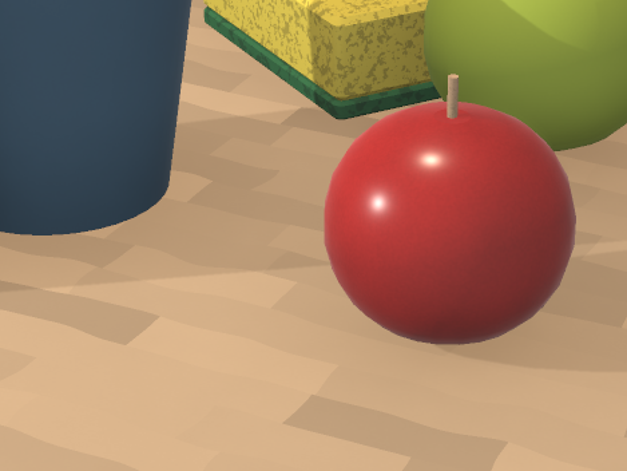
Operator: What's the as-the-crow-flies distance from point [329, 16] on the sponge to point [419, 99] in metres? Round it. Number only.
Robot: 0.04
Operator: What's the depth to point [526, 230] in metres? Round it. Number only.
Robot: 0.43
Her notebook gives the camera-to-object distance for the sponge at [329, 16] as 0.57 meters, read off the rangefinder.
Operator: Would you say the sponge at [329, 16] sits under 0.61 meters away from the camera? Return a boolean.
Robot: true
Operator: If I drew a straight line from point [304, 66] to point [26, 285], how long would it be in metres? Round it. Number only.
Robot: 0.14
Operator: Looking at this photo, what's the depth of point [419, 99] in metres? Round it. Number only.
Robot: 0.59
